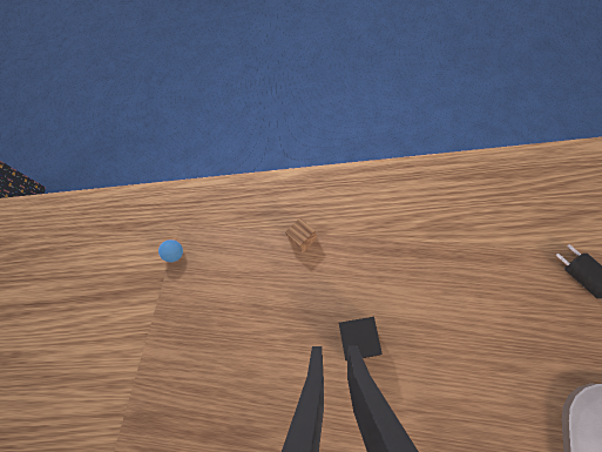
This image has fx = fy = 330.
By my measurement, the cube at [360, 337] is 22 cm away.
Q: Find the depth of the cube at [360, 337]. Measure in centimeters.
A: 22 cm
